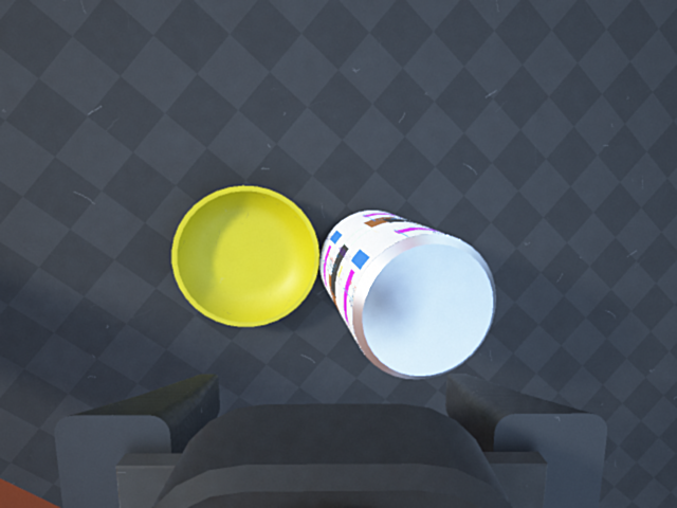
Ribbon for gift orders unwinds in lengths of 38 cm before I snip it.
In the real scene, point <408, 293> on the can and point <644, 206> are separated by 27 cm, point to point.
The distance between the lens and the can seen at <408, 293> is 20 cm.
